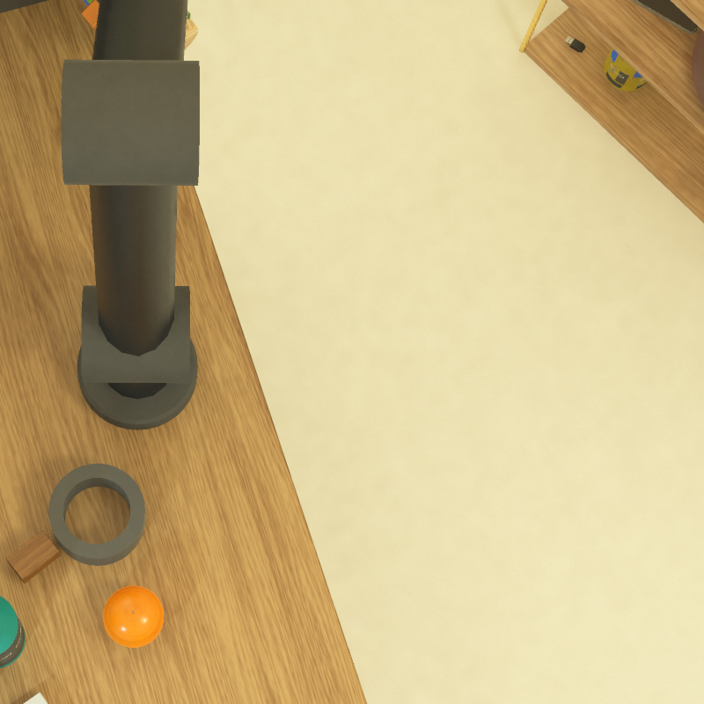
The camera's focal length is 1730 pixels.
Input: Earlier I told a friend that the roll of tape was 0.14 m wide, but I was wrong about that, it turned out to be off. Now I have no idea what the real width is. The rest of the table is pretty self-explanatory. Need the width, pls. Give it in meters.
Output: 0.11
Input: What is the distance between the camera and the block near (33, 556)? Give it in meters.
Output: 1.95
